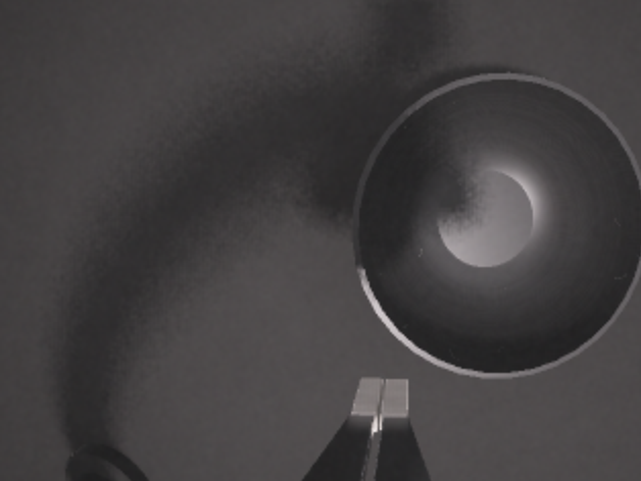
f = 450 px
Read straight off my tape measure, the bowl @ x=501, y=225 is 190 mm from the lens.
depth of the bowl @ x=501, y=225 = 190 mm.
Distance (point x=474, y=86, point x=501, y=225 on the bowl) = 71 mm.
